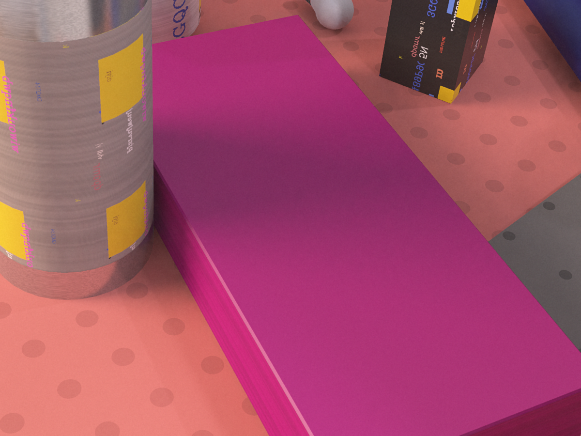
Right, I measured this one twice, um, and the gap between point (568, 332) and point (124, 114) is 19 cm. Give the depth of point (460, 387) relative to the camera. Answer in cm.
34.3
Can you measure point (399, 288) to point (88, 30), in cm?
13.9
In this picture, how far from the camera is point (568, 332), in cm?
40.8
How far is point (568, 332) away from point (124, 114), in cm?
19
